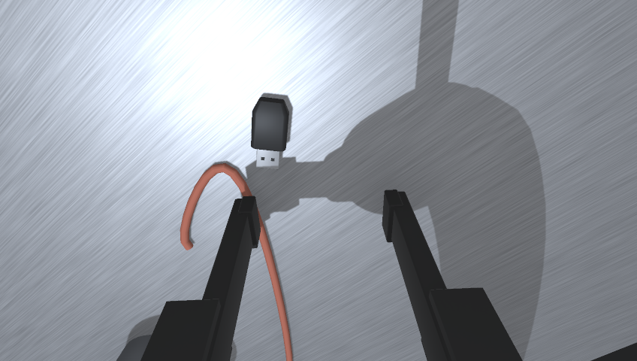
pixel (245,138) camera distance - 18 cm.
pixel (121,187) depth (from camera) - 20 cm.
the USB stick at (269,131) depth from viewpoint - 17 cm.
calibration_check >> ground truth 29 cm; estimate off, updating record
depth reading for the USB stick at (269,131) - 29 cm.
